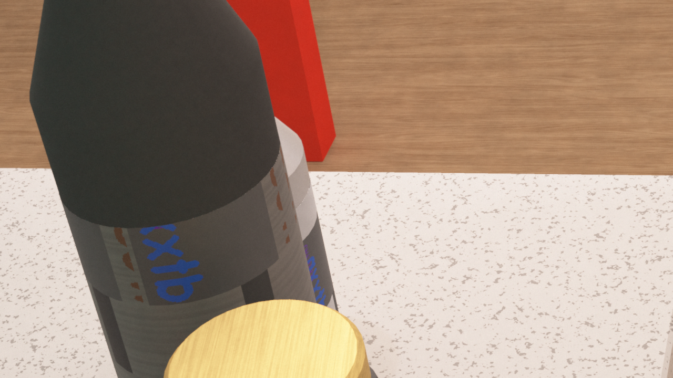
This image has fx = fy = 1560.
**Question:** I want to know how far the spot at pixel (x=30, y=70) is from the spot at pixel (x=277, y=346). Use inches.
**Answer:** About 99 in

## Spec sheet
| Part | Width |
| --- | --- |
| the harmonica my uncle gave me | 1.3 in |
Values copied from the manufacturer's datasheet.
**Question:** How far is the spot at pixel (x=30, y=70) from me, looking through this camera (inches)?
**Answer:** About 114 in

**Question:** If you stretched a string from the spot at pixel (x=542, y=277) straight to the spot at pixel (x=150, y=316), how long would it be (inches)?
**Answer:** About 9 in

